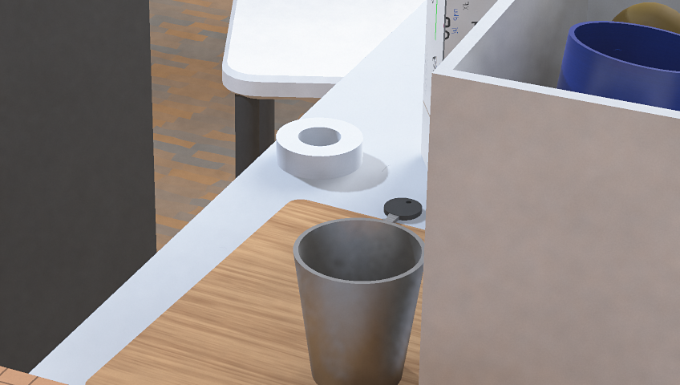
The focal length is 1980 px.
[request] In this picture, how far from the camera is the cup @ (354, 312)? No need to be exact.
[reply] Roughly 115 centimeters
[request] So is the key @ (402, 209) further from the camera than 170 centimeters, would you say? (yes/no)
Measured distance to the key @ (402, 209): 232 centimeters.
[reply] Yes
